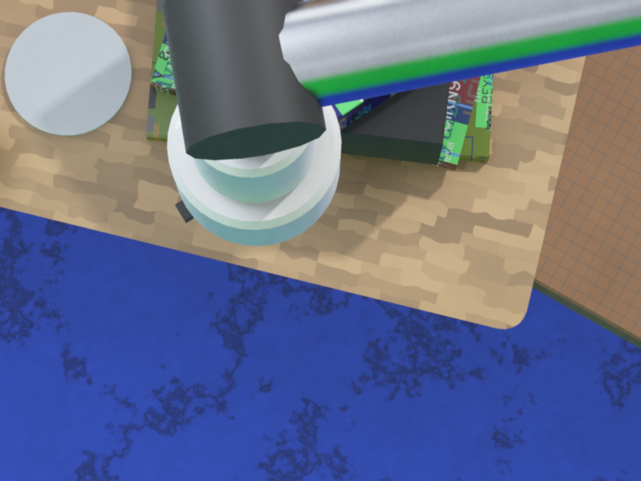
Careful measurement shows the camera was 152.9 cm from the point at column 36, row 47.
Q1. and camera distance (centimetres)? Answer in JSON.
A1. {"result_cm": 152.9}

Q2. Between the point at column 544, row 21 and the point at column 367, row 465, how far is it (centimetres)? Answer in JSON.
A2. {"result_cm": 153.5}

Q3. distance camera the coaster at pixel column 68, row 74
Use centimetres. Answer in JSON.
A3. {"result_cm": 152.5}

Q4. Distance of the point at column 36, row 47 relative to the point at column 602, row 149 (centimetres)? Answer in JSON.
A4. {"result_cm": 46.3}

